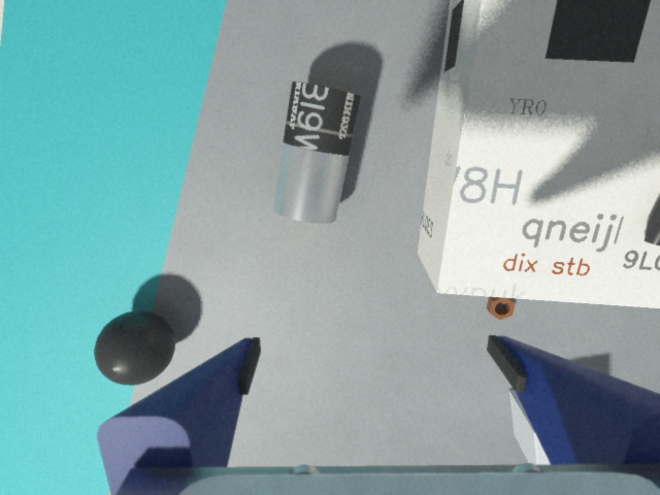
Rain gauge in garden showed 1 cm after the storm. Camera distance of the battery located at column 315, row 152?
17 cm
